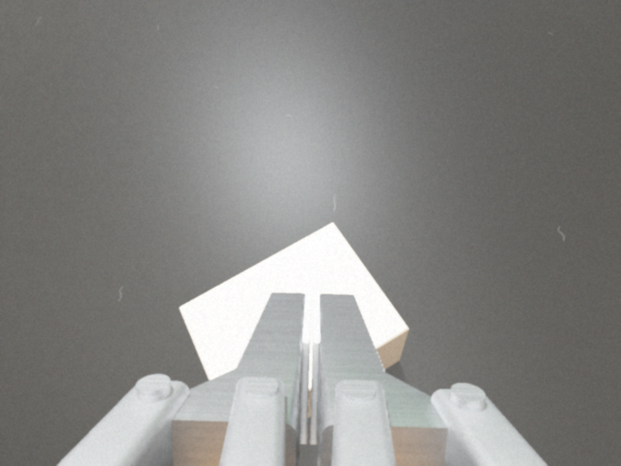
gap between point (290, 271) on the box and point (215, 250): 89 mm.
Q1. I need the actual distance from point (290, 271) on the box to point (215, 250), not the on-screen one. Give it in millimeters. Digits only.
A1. 89

